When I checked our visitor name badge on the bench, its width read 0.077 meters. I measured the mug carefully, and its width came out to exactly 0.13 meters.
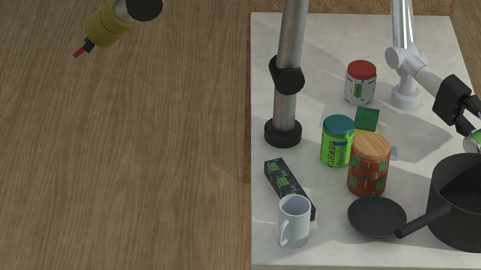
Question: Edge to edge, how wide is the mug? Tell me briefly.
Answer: According to the information above, 0.13 meters.

